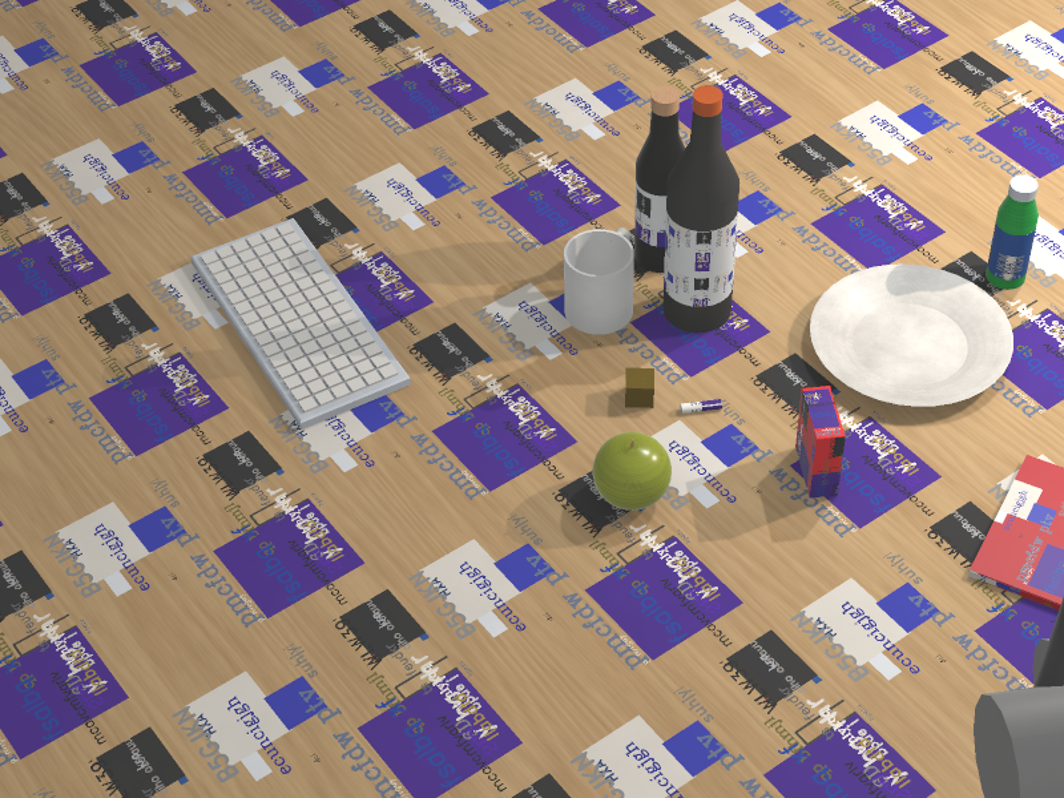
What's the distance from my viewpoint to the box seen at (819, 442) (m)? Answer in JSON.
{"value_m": 1.99}
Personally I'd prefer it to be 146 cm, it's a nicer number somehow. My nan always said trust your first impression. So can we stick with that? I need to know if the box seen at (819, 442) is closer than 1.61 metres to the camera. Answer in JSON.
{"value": false}
